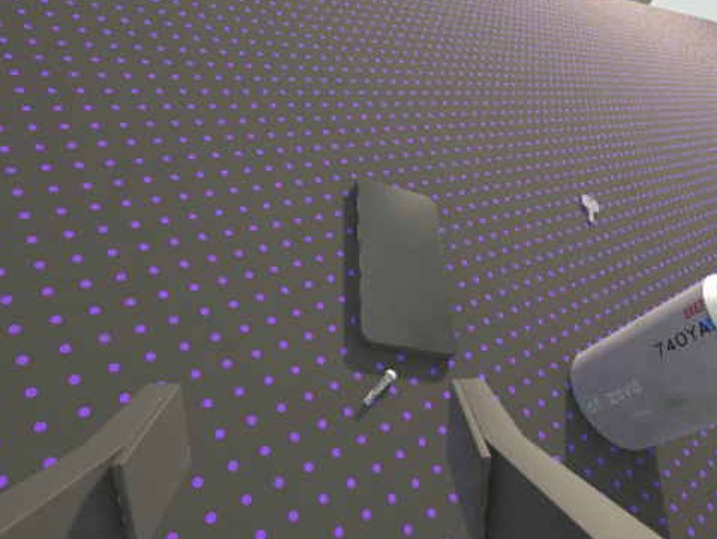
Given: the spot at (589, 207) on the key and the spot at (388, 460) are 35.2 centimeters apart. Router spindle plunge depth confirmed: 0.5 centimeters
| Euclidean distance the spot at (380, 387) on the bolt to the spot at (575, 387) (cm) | 14.6 |
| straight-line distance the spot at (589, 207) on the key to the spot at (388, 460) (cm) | 35.2 |
